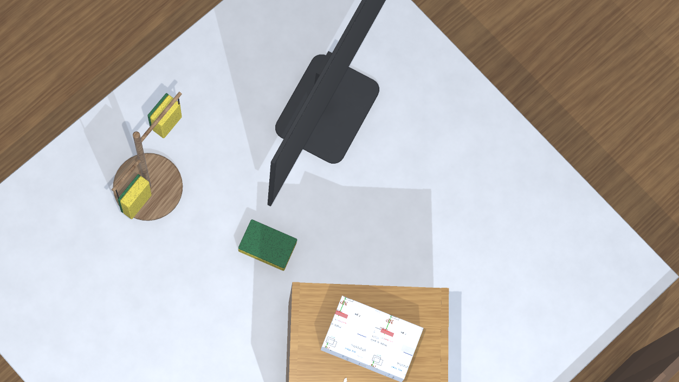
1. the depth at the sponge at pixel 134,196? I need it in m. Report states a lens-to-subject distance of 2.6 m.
2.6 m
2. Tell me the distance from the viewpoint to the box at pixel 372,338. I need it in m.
2.46 m
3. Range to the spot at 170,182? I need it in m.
2.74 m
